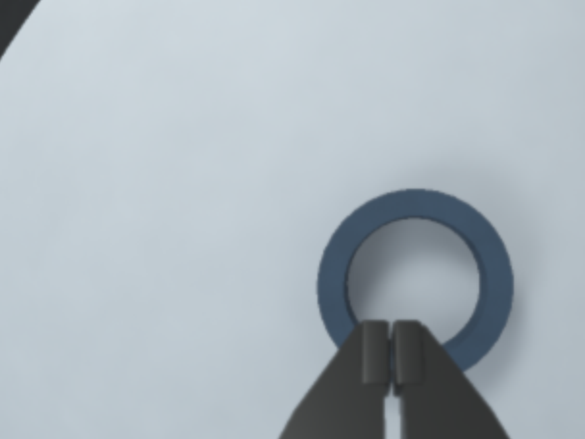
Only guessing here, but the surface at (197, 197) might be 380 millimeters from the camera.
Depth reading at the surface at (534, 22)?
~248 millimeters

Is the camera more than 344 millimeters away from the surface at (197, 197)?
No

